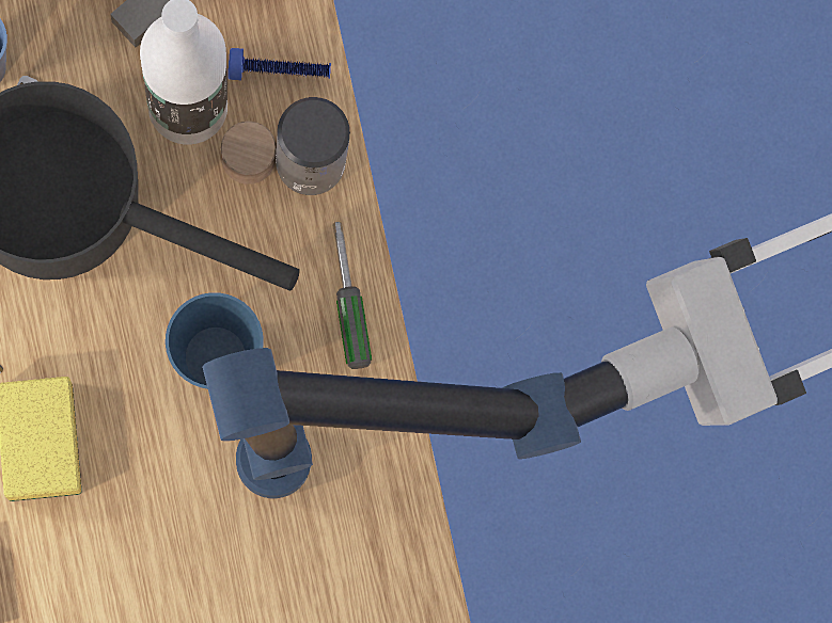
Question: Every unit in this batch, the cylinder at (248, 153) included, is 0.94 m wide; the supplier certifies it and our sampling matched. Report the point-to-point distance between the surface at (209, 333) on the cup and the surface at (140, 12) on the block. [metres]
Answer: 0.31 m

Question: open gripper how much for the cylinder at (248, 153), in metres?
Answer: It looks closer to 0.05 m, so I'd double-check that 0.94 m.

